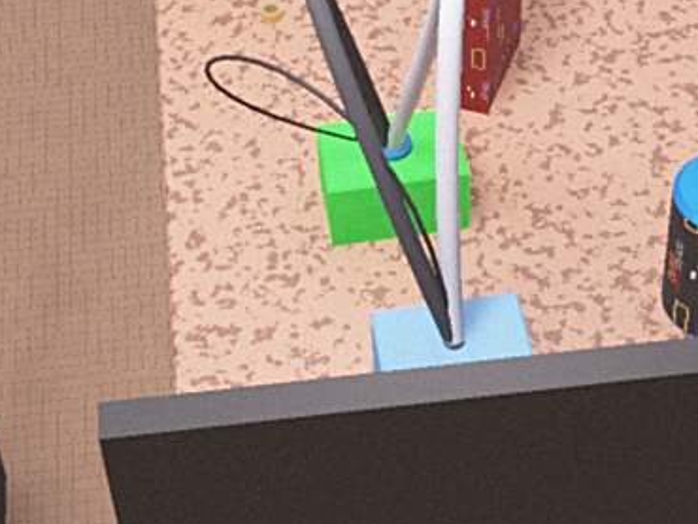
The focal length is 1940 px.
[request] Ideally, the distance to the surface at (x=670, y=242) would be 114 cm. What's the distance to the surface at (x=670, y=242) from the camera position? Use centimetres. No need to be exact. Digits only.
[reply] 122
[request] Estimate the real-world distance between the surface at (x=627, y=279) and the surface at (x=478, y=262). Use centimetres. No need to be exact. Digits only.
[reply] 10
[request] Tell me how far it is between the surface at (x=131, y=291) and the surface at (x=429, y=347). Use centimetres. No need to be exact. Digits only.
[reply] 147
